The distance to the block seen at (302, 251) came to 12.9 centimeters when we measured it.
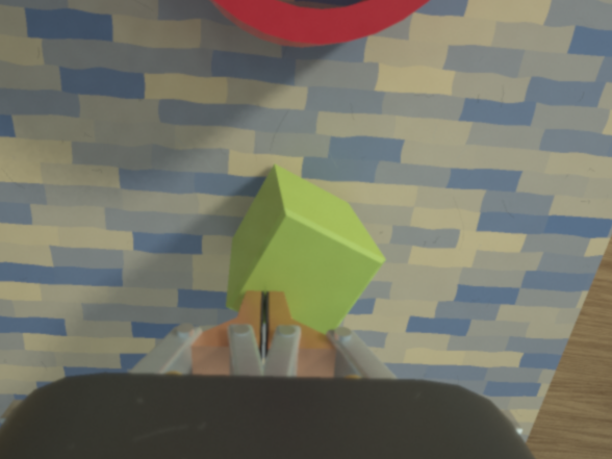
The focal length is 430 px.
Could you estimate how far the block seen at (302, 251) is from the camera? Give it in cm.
12.9 centimeters
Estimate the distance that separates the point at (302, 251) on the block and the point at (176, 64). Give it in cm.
8.9 centimeters
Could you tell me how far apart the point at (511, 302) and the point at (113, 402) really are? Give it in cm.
20.2 centimeters
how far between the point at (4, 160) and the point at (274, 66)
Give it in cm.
11.4 centimeters
